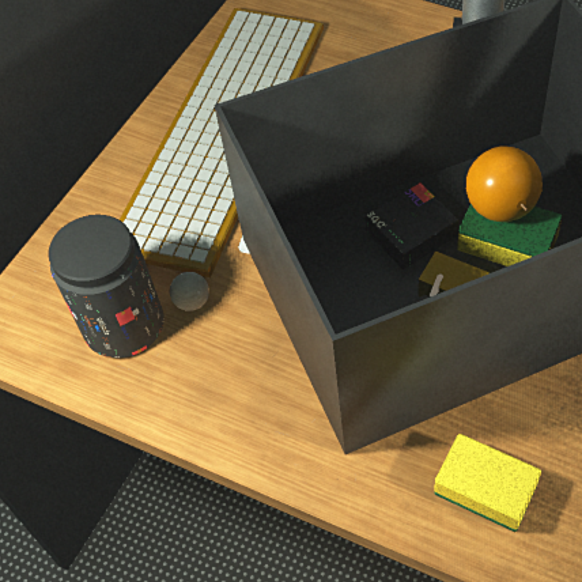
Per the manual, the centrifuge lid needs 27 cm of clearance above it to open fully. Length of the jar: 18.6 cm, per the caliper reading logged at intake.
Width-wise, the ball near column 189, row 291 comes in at 4.7 cm.
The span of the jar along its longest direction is 18.6 cm.
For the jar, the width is 10 cm.
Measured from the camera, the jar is 110.4 cm away.
